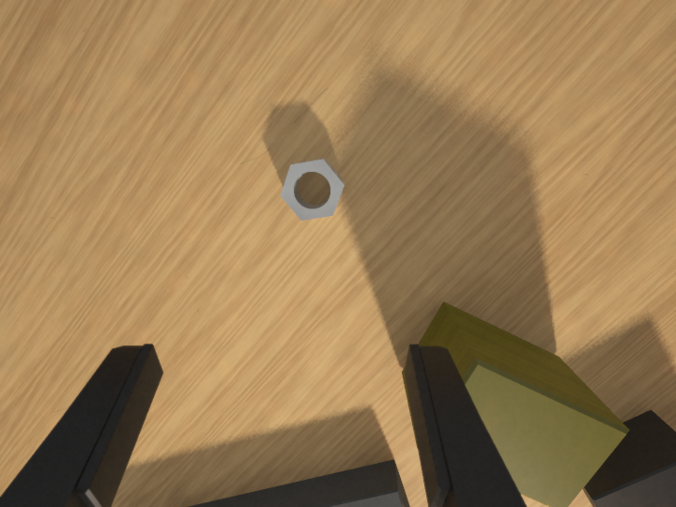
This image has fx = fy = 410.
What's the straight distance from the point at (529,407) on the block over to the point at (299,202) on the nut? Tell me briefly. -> Estimated: 12.6cm.
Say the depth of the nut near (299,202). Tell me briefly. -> The depth is 18.8cm.
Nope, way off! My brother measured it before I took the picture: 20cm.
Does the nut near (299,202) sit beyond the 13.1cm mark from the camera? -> yep
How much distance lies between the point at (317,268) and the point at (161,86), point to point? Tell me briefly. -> It comes to 12cm.
